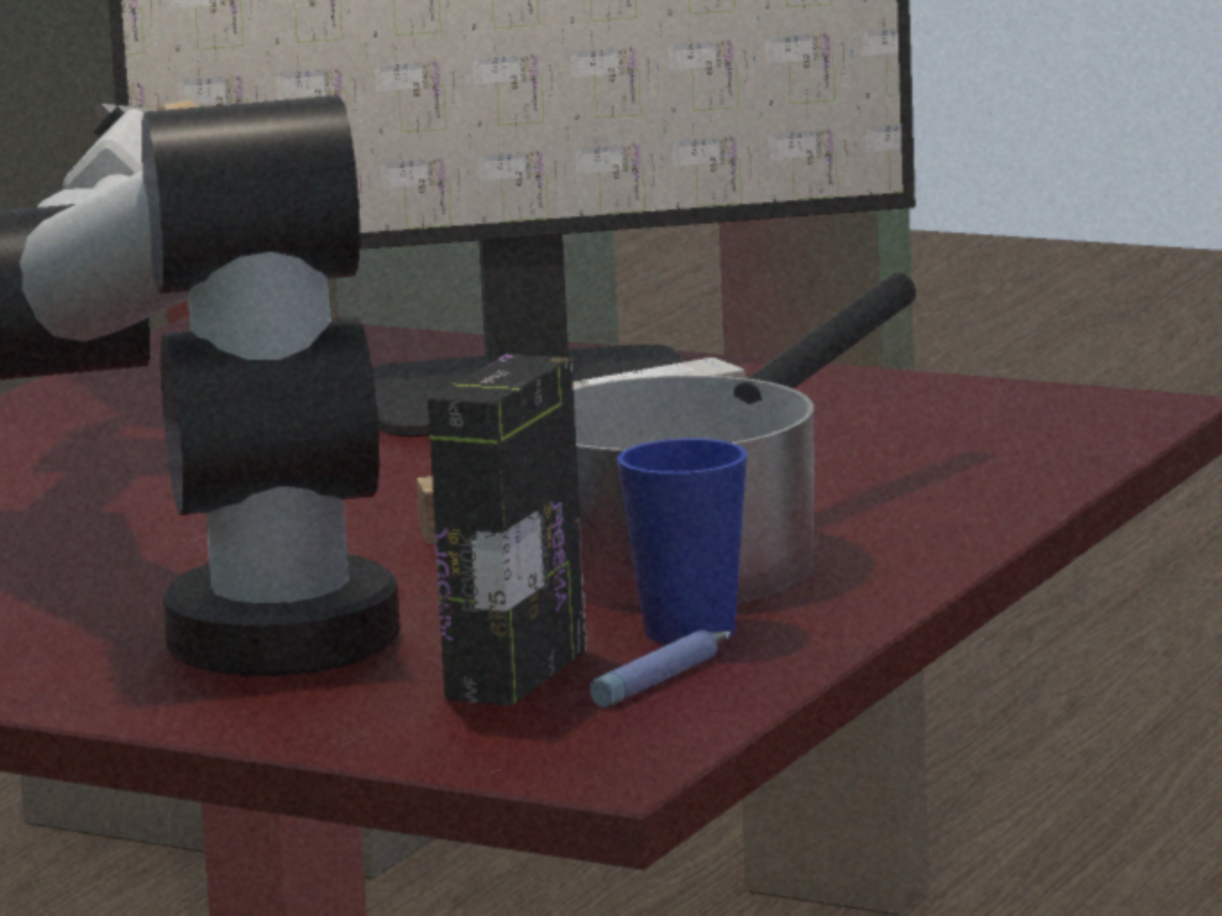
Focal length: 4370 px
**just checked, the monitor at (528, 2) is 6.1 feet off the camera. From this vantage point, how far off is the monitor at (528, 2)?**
6.1 feet

